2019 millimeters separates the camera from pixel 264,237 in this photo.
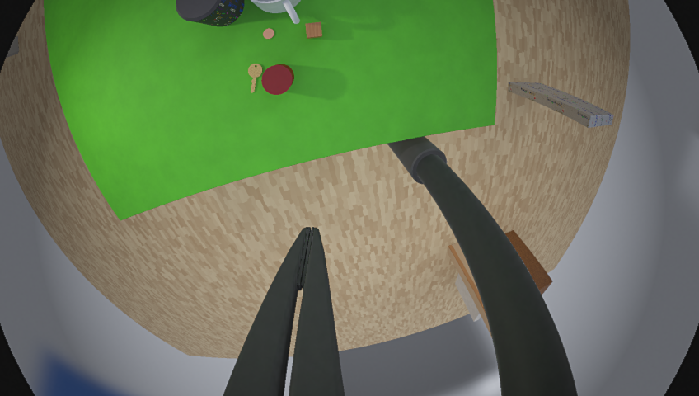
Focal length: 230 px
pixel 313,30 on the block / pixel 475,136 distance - 1820 millimeters.
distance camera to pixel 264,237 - 2019 millimeters.
